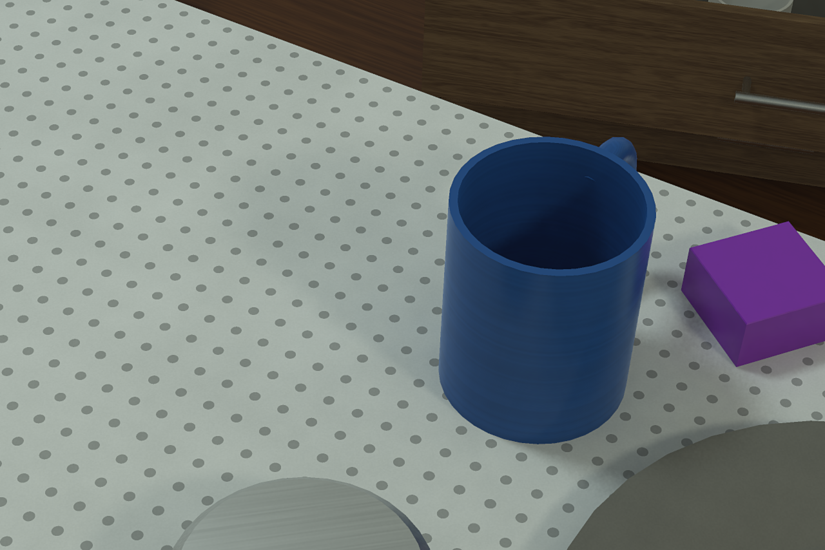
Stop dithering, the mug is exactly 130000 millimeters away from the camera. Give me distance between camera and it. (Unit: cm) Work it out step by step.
130000 millimeters can't be right, so I'll go by the picture.
Real span ≈ 6.8 cm
Edge pixels: (443, 282), (642, 294)
Apparent span = √((642 - 443)² + (294 - 282)²) = 199 px
Focal length ≈ 1680 px
Depth = focal length × real span / apparent span = 1680 × 6.8 / 199 = 57.4 cm
